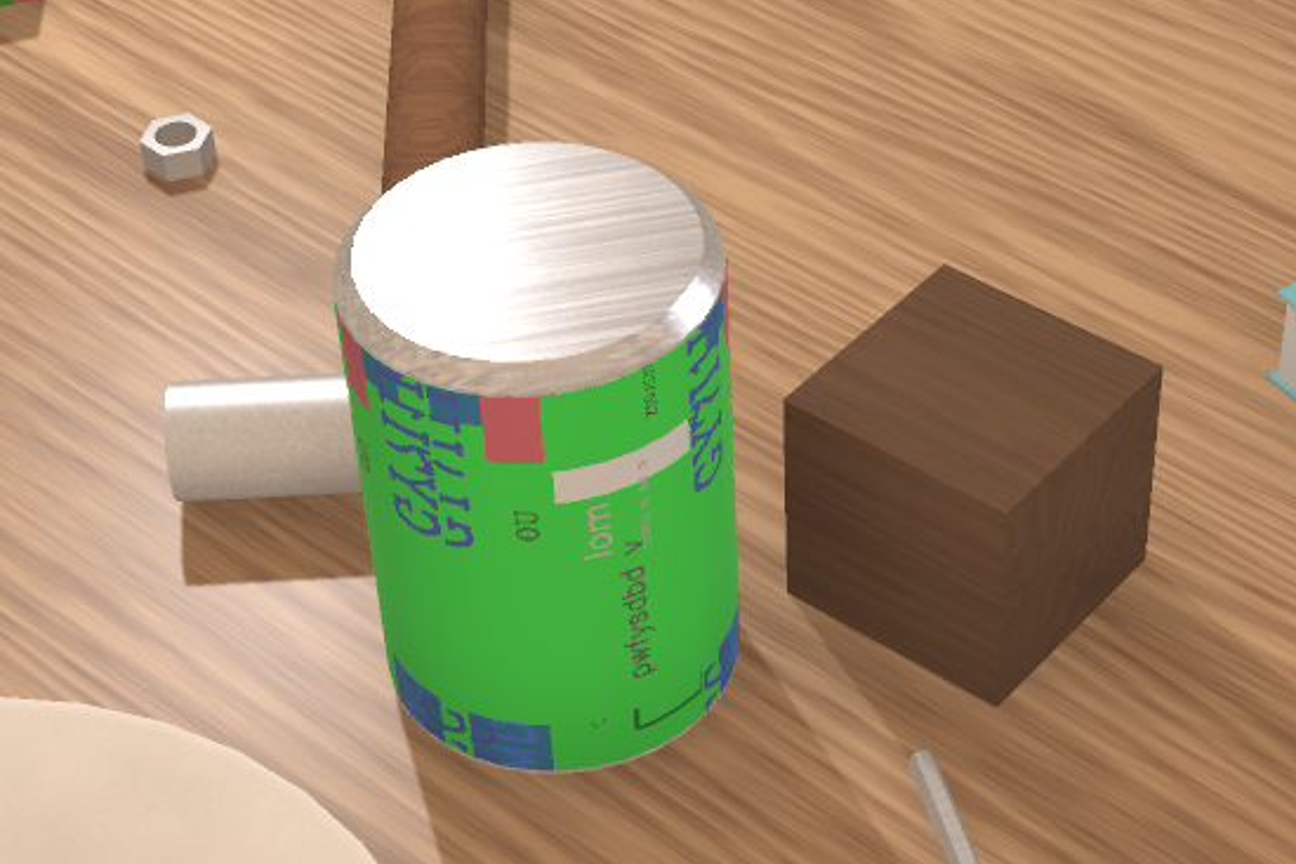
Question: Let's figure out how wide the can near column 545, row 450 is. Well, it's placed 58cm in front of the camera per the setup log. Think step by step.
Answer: Distance ≈ 58.0 cm, as given
Edges: (362, 484), (731, 431)
Size in the image = √((731 − 362)² + (484 − 431)²) = 373 px
Focal length ≈ 3010 px
Physical size = distance × size in the image ÷ focal length = 58.0 × 373 ÷ 3010 = 7.2 cm
